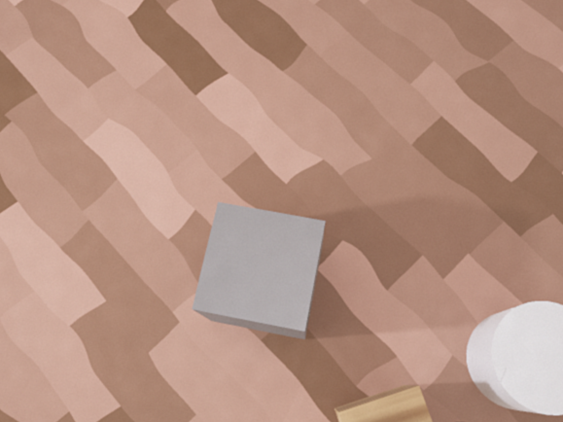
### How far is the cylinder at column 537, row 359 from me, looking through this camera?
approximately 184 mm

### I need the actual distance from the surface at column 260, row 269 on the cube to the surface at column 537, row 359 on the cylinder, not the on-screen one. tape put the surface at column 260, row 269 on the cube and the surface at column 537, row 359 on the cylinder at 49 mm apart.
49 mm

